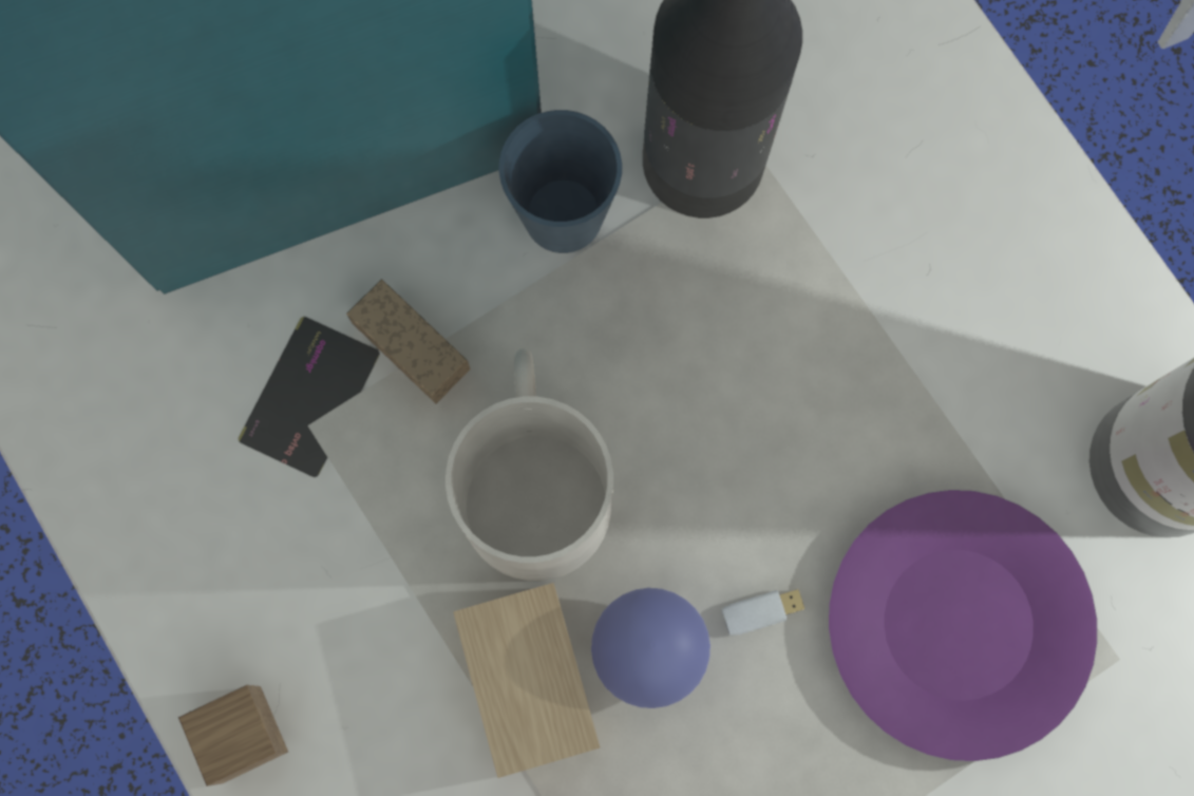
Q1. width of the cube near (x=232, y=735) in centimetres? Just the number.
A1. 4.7

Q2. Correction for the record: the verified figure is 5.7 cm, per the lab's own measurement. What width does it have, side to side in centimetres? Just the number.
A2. 5.7

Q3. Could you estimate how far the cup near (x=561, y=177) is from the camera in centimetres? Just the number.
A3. 121.1

